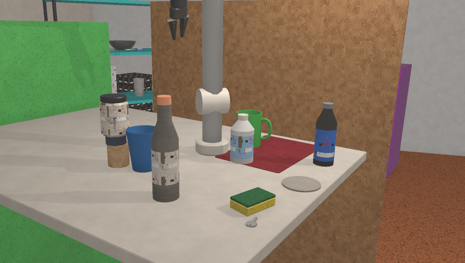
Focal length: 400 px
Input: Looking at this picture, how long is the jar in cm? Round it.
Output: 11 cm.
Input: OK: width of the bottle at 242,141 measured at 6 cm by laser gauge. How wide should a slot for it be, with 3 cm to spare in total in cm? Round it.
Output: 9 cm.
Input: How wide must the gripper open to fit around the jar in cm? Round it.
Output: 7 cm.
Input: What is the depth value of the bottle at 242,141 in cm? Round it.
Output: 103 cm.
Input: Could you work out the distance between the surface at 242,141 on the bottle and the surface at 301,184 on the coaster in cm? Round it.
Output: 20 cm.
